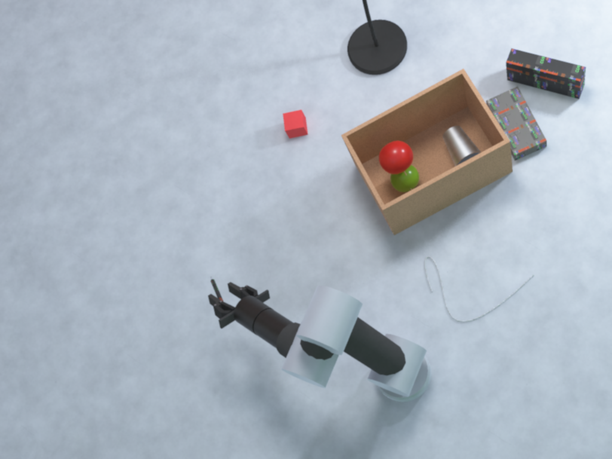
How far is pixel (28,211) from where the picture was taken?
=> The scene depth at pixel (28,211) is 2.49 m.
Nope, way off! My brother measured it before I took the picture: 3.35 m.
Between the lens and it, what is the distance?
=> The distance from the camera to pixel (28,211) is 3.35 m.
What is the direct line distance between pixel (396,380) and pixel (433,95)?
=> The direct distance between pixel (396,380) and pixel (433,95) works out to 0.84 m.
